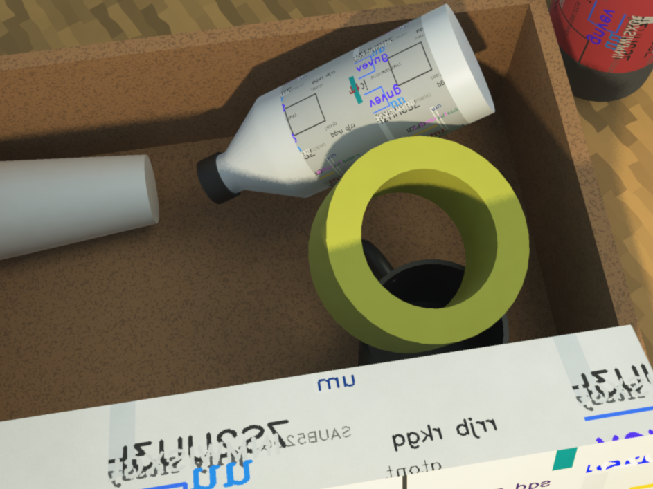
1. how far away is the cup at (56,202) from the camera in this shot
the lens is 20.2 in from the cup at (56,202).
20.2 in.
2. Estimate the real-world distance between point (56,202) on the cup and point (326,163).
6.4 in.
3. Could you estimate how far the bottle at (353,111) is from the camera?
17.6 in.
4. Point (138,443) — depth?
12.8 in.
